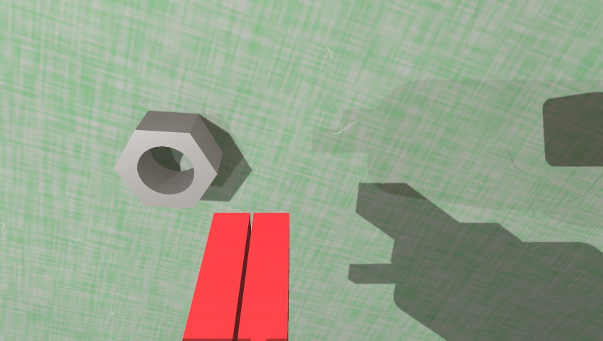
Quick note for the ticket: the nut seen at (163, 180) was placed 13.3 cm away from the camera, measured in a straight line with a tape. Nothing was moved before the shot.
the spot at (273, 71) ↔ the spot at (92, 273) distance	10.2 cm
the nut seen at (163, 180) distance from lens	13.3 cm
